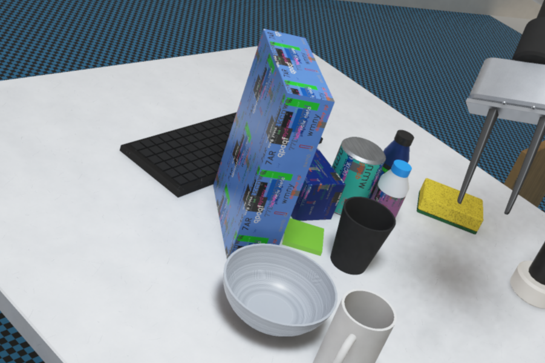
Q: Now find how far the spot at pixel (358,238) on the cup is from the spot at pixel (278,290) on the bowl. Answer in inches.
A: Straight line: 5.3 inches.
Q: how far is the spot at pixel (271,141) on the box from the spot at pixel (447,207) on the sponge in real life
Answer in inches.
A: Approximately 18.1 inches.
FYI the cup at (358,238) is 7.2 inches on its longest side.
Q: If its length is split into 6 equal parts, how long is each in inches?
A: That would be 1.2 inches.
